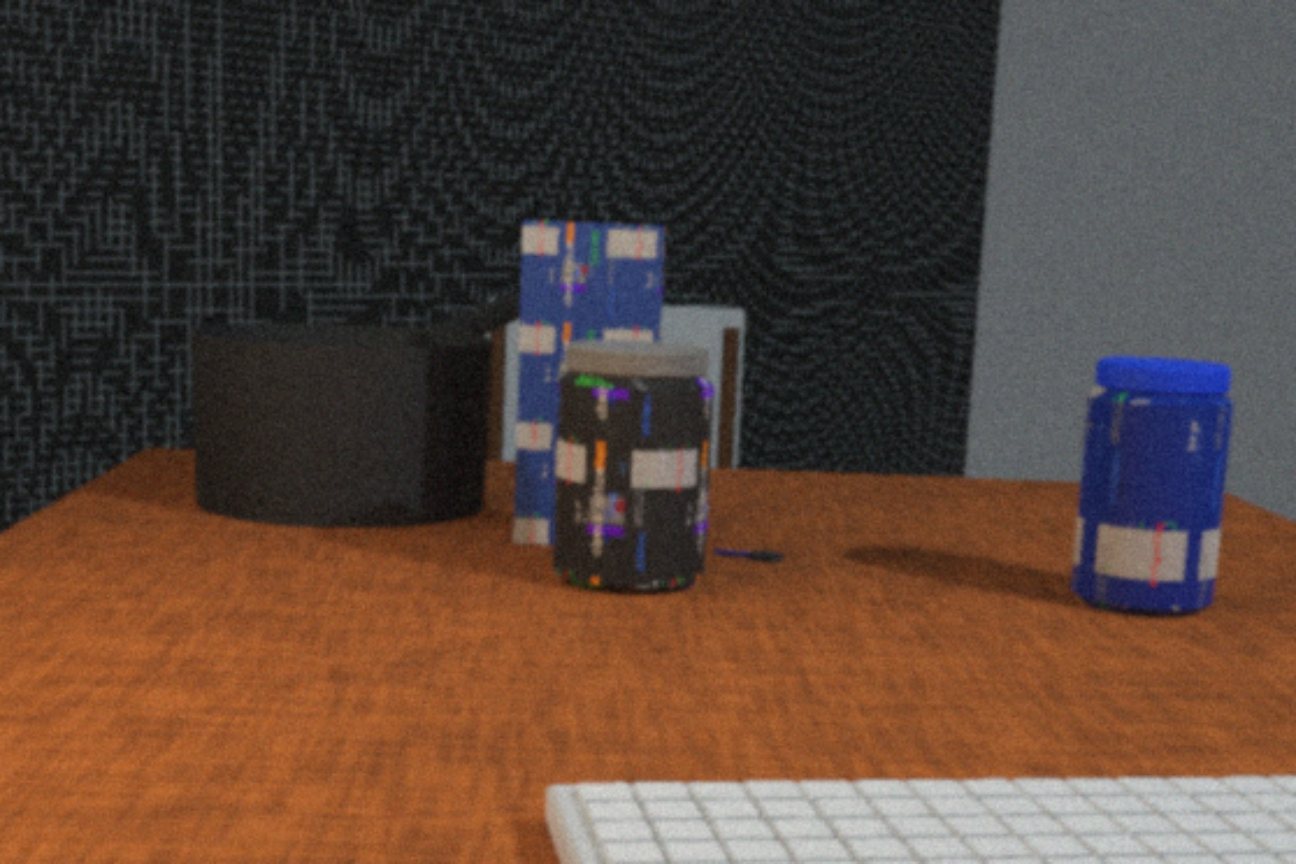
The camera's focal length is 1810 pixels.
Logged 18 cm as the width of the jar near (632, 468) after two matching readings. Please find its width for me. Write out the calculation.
Real span = 18.0 cm (from the question)
No estimate is needed, so the answer is 18.0 cm.
